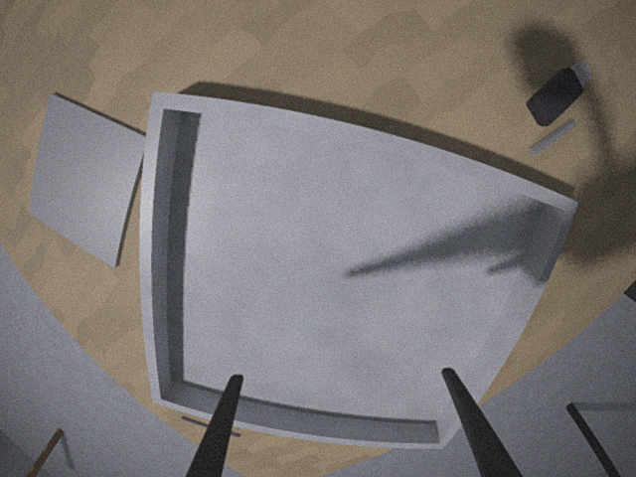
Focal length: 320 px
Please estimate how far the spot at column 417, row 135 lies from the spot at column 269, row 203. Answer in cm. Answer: about 8.8 centimetres
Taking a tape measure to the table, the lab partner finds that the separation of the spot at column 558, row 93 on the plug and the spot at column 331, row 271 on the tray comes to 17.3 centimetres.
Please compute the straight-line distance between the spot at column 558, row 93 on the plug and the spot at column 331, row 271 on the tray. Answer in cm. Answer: 17.3 centimetres
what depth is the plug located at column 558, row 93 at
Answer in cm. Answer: about 13.5 centimetres
